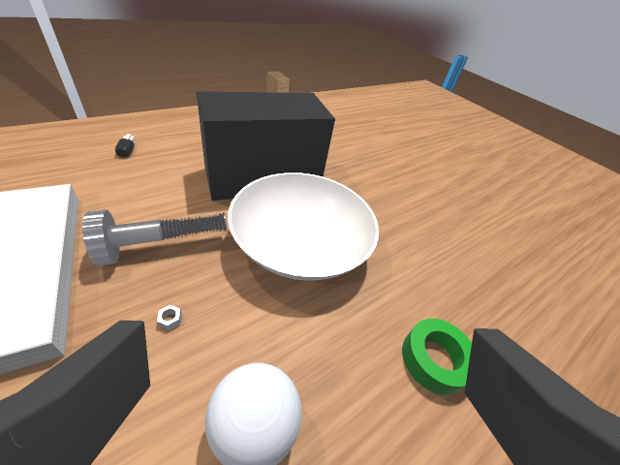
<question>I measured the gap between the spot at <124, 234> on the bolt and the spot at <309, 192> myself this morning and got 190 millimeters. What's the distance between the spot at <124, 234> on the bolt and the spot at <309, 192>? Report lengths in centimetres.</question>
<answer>19</answer>
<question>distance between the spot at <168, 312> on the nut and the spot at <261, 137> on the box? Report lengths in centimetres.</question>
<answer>18.9</answer>
